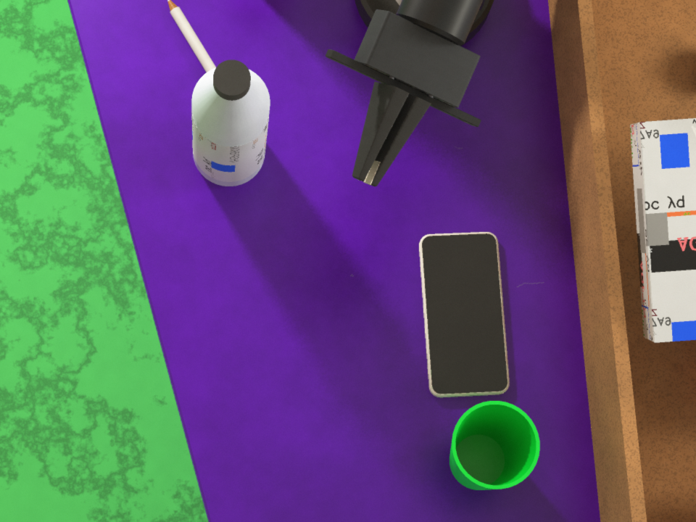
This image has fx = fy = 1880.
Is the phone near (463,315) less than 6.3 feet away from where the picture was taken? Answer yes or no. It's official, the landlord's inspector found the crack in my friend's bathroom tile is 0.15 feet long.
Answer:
Yes
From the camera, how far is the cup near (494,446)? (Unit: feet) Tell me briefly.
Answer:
Around 5.4 feet.
